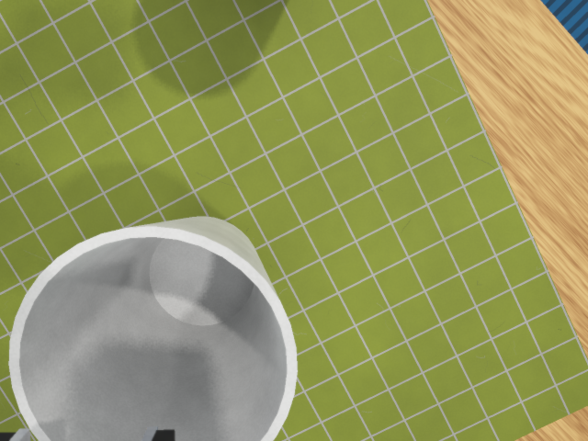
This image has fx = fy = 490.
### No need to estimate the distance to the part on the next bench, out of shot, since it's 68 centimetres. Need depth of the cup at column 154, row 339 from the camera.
22 centimetres

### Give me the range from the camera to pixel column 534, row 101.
24.3 centimetres

